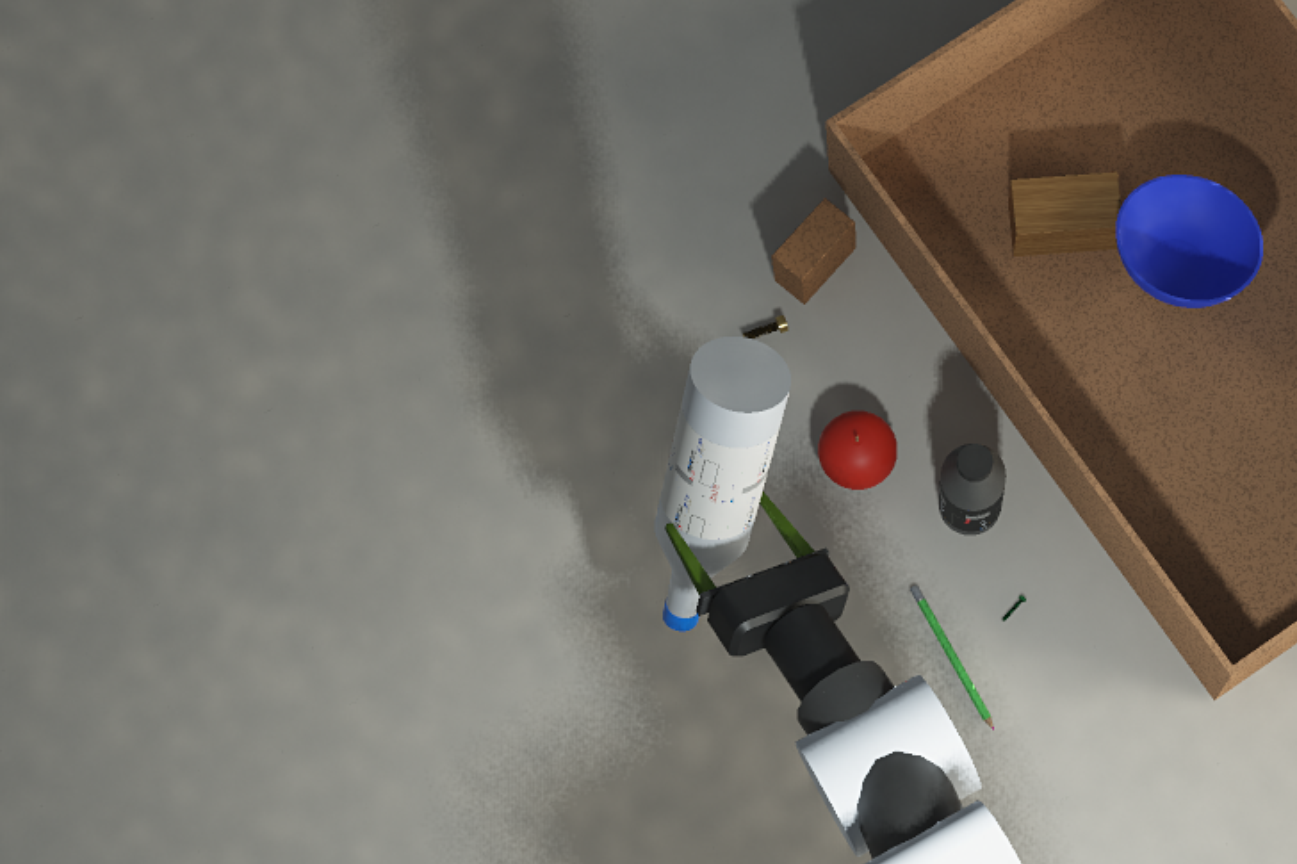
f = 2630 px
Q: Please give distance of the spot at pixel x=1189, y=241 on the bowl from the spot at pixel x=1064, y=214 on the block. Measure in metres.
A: 0.12 m
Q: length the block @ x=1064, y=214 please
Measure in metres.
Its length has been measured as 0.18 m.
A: 0.18 m
